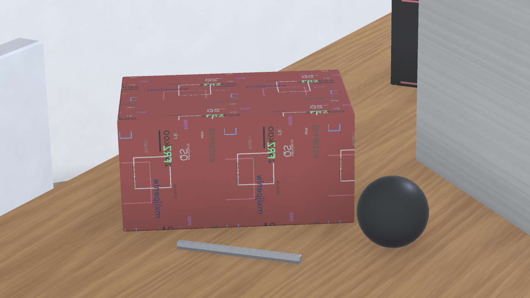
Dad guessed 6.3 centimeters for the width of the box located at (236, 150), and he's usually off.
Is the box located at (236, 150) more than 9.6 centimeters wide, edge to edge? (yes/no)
yes
